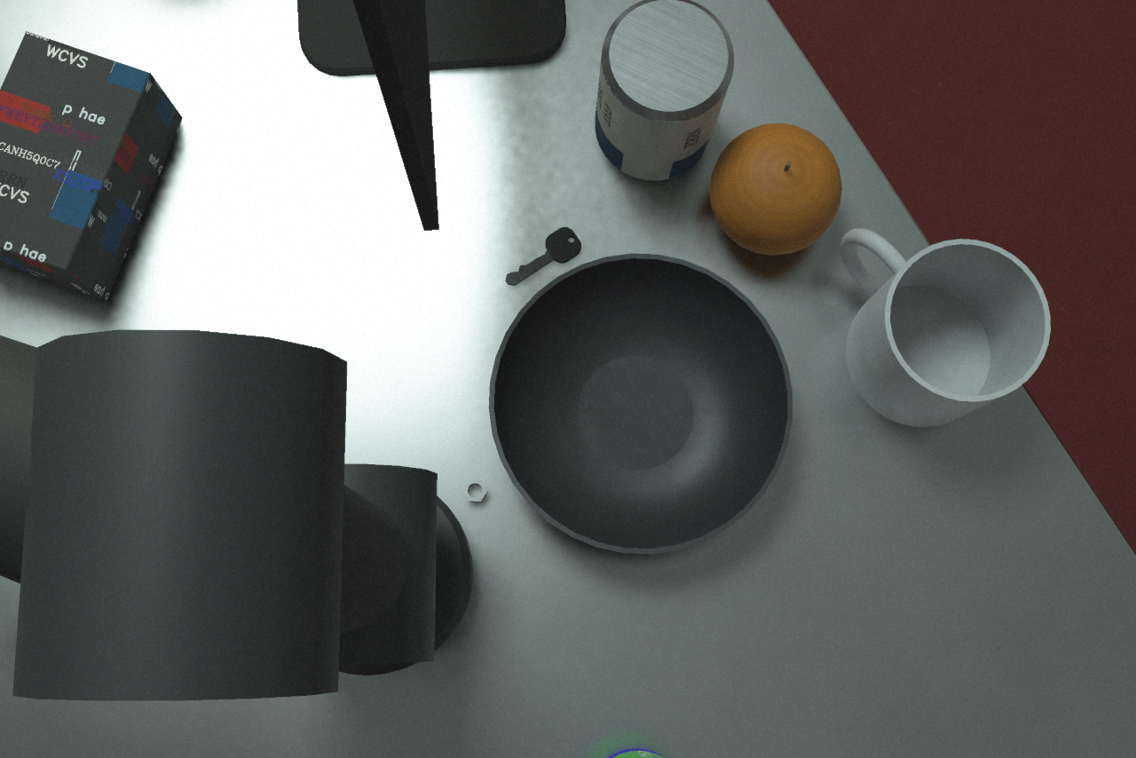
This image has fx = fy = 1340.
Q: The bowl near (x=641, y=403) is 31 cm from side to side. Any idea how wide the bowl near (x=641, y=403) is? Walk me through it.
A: Physical size: about 31.0 cm (as stated)
No estimate is needed, so the answer is 31.0 cm.
